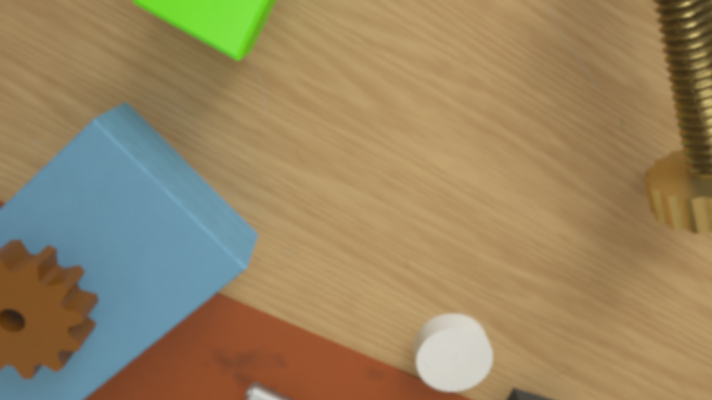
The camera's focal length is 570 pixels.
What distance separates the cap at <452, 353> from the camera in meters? 0.245 m.
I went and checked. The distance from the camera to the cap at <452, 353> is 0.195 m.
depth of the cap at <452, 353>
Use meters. 0.195 m.
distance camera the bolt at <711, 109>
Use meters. 0.152 m.
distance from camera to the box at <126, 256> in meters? 0.16 m.
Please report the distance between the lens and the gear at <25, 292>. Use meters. 0.151 m.
